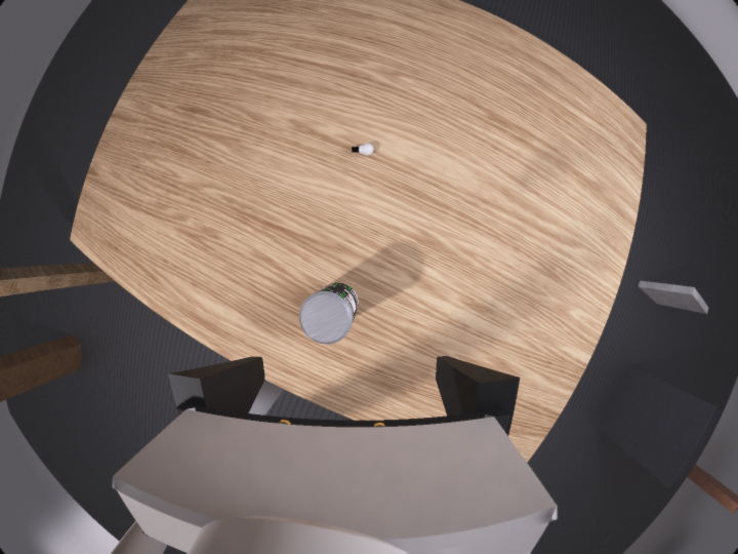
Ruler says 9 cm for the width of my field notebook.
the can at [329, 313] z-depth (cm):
33
